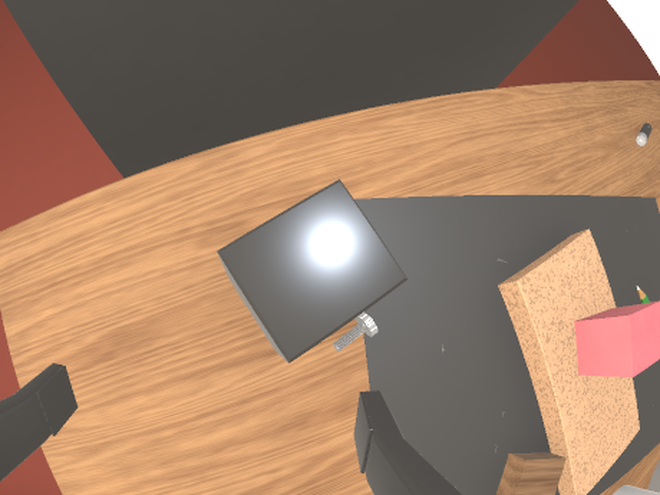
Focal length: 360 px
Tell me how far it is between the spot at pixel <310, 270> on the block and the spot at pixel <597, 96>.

Approx. 412 mm

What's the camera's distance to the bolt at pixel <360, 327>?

Approx. 182 mm

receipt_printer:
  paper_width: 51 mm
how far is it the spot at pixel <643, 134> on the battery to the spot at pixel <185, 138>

Approx. 743 mm

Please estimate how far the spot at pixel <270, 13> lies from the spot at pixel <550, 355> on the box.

Approx. 504 mm

